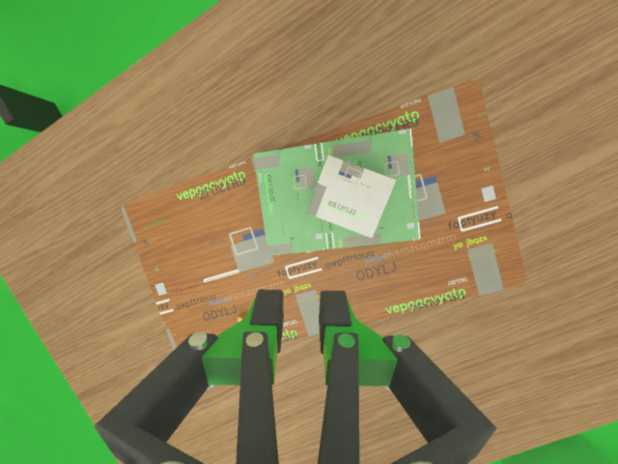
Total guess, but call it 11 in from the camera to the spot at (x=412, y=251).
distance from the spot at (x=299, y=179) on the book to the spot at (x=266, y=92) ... 5 in
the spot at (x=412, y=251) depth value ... 13 in
